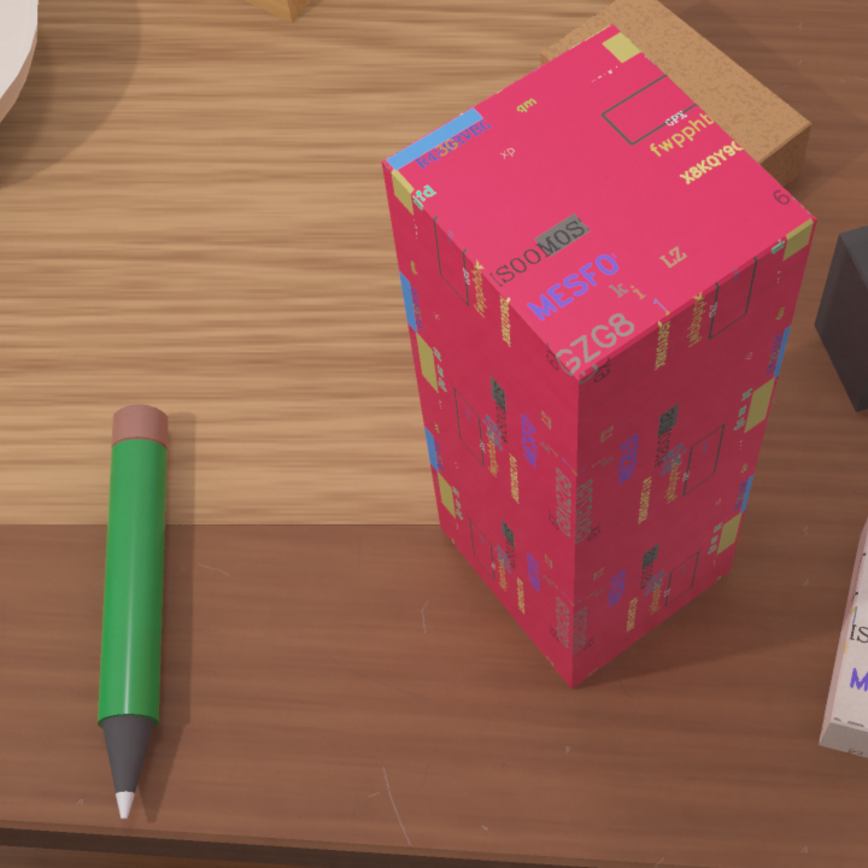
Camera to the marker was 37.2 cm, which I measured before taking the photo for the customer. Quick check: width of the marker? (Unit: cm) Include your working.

Distance from the camera ≈ 37.2 cm, as given
Edges: (104, 611), (162, 613)
Size in pixels = sqrt((162 - 104)^2 + (613 - 611)^2) = 58 px
Focal length ≈ 1560 px
Physical size = distance from the camera * size in pixels / focal length = 37.2 * 58 / 1560 = 1.4 cm
